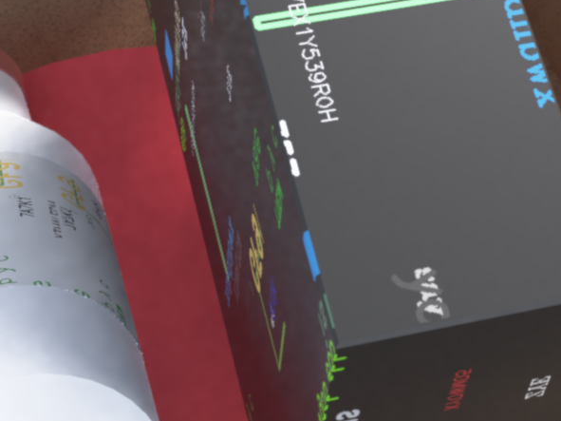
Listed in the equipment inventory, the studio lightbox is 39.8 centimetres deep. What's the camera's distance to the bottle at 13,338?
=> about 42.7 centimetres
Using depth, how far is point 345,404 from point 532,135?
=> about 6.6 centimetres
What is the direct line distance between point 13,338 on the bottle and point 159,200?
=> about 21.2 centimetres
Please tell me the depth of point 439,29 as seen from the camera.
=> about 38.8 centimetres
